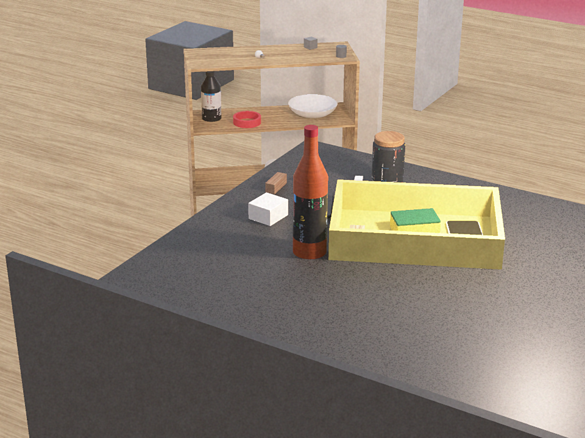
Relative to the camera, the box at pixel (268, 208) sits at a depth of 2.6 m.
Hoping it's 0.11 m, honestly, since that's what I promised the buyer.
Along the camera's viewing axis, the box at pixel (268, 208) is 2.6 m out.
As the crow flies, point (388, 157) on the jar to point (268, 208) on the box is 0.34 m.
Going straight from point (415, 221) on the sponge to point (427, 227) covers 0.03 m.
